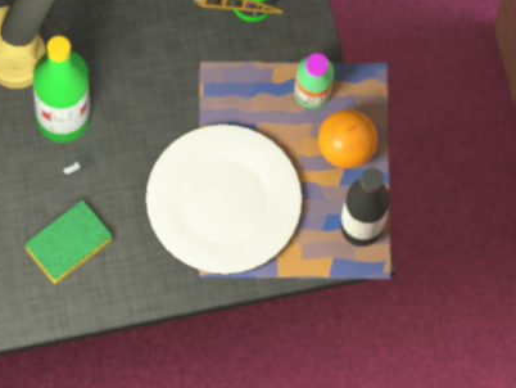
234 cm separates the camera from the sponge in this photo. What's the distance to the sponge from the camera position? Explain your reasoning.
Depth = 234.0 cm (your figure)
No estimate is needed, so the answer is 234.0 cm.
